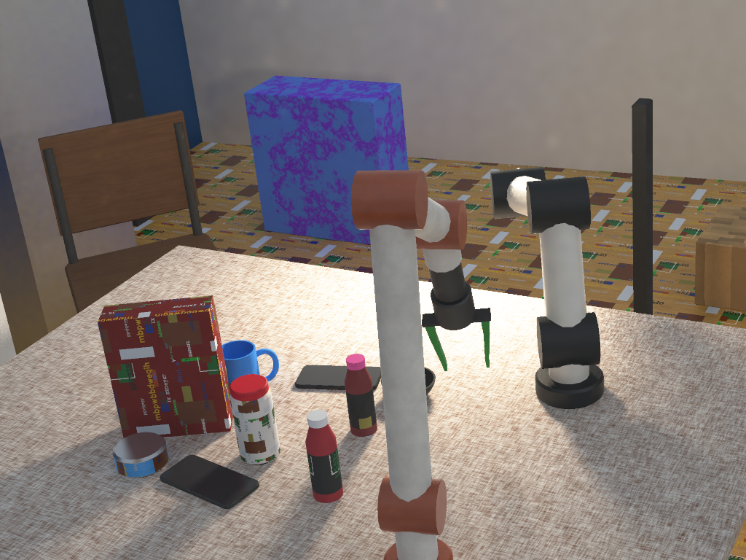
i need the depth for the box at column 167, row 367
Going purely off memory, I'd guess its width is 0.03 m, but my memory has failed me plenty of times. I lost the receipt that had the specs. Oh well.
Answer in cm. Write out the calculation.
Actual size: about 18.5 cm
Edge pixels: (109, 374), (224, 362)
Size in pixels = sqrt((224 - 109)^2 + (374 - 362)^2) = 116 px
Focal length: about 1220 px
Distance = focal length * actual size / size in pixels = 1220 * 18.5 / 116 = 194.6 cm
